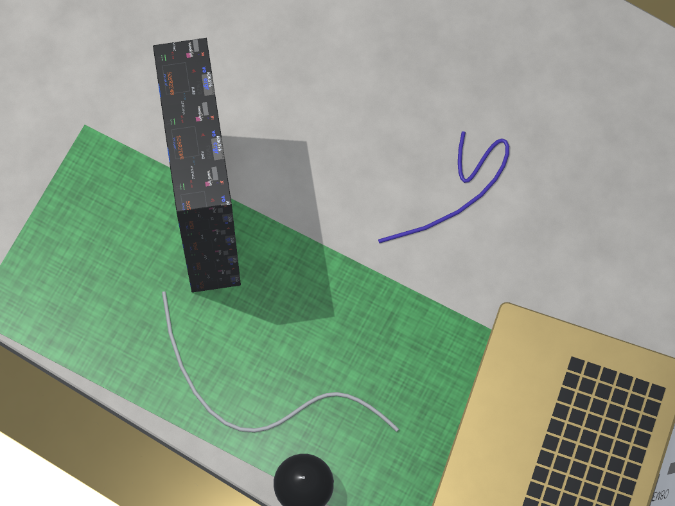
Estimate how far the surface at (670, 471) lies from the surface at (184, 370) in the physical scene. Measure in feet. 1.8 ft
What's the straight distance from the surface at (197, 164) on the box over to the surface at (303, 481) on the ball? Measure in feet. 1.2 ft
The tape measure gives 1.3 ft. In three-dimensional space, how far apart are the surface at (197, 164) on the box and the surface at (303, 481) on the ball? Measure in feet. 1.3 ft
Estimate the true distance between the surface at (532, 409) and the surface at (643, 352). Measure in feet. 0.5 ft
